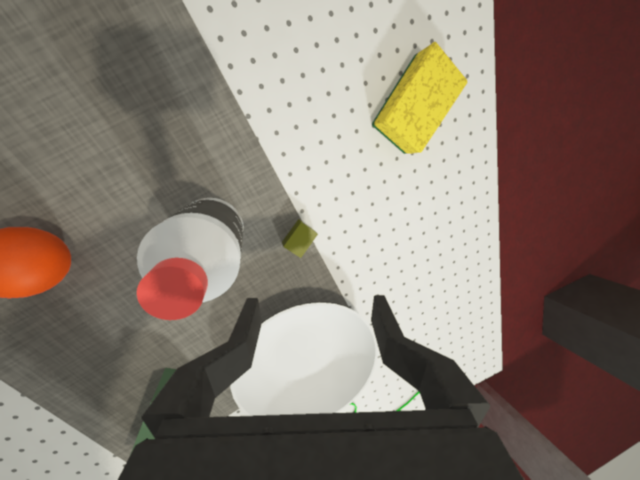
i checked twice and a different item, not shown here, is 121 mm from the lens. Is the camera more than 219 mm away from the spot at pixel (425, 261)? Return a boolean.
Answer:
true
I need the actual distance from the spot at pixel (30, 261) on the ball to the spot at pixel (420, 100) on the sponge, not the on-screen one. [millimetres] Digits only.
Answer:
358
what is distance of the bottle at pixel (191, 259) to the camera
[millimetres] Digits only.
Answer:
137
